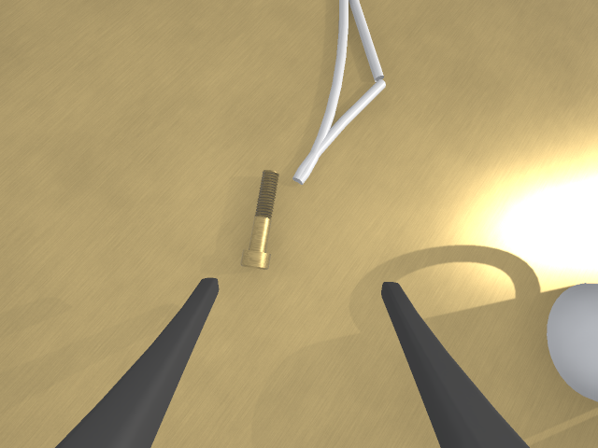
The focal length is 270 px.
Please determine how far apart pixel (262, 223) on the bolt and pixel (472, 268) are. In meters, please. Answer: Around 0.135 m
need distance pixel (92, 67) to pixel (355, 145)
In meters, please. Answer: Around 0.167 m
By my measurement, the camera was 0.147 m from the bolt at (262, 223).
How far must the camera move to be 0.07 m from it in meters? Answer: 0.077 m
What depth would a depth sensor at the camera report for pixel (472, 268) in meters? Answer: Around 0.171 m
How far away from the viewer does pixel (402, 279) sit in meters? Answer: Around 0.165 m
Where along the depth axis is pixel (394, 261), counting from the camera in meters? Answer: Around 0.166 m
